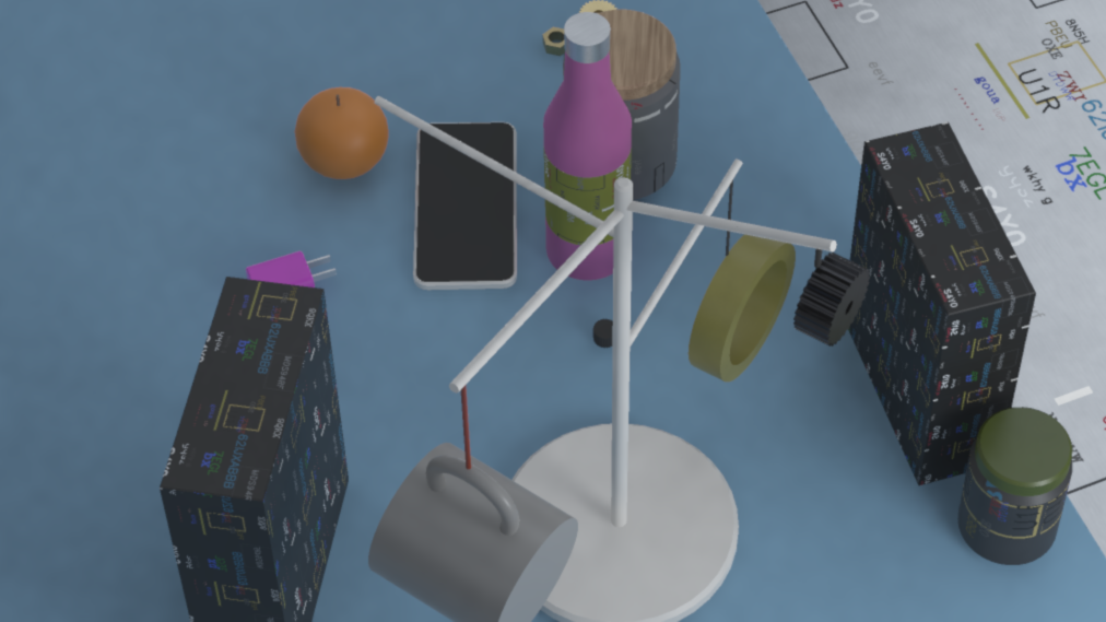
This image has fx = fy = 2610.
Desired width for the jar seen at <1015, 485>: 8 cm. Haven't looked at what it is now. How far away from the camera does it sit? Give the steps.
Physical span ≈ 6.4 cm
Edges: (967, 473), (1064, 498)
Apparent span = √((1064 - 967)² + (498 - 473)²) = 100 px
Depth = focal length · physical span / apparent span = 2610 · 6.4 / 100 = 167.0 cm
